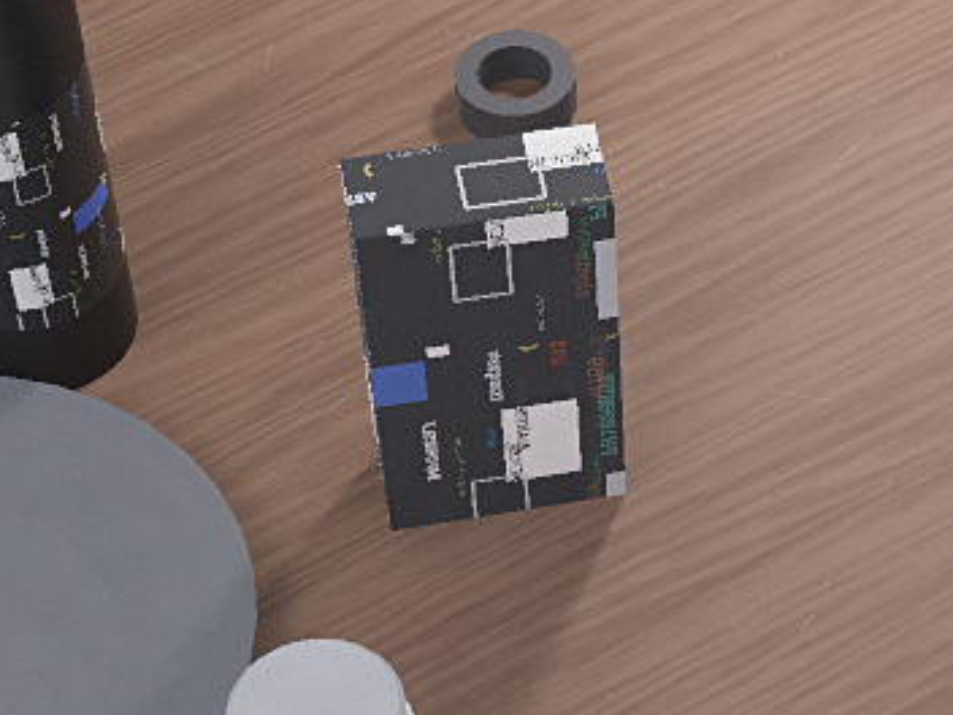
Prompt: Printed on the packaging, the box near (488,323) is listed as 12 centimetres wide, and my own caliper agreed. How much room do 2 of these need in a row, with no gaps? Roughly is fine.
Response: 24 centimetres.

